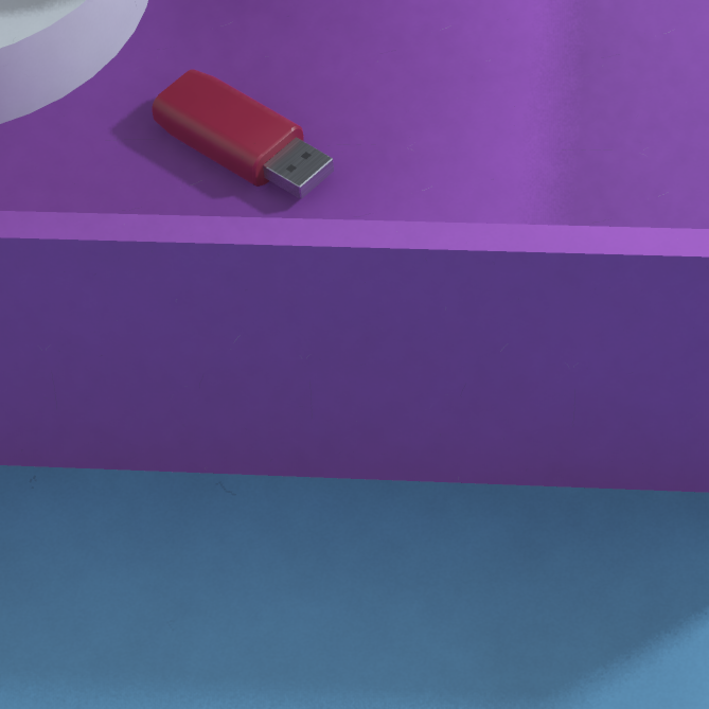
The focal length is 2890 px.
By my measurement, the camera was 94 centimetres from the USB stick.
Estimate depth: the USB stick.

94 centimetres

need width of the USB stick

2.5 centimetres

